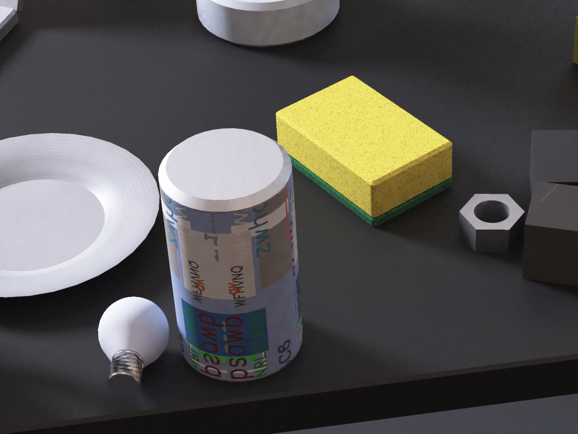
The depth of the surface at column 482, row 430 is 183.4 cm.
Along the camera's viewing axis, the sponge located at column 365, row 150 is 95 cm out.
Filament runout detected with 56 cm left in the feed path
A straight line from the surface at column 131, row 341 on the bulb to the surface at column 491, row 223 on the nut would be 21.9 cm long.
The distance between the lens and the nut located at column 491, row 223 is 91.8 cm.
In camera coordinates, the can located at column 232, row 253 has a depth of 79.4 cm.
